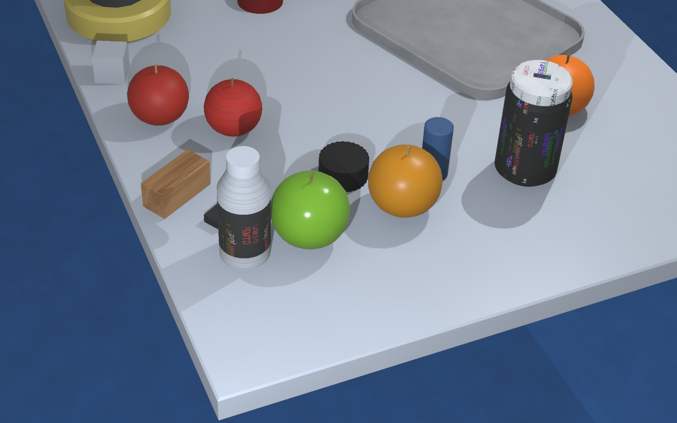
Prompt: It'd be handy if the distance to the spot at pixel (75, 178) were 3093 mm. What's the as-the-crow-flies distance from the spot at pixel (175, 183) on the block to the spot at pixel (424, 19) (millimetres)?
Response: 439 mm.

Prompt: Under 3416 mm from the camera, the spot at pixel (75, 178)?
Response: Yep.

